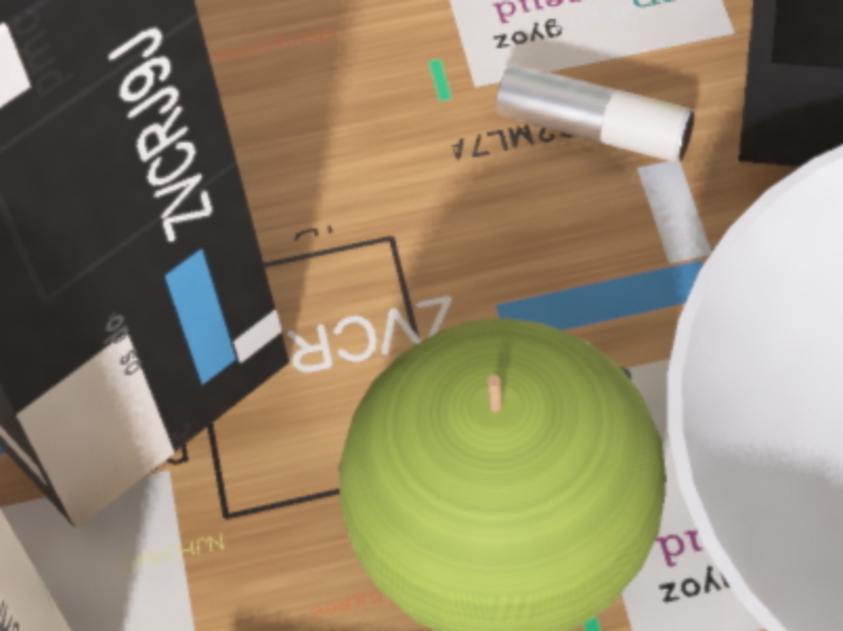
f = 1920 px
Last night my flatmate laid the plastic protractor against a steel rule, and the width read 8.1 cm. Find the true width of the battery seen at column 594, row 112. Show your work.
Distance ~ 49.3 cm
Opposite edges: (587, 137), (601, 86)
Size in the image = sqrt((601 - 587)**2 + (137 - 86)**2) = 53 px
True size = distance * size in the image / focal length = 49.3 * 53 / 1920 = 1.4 cm
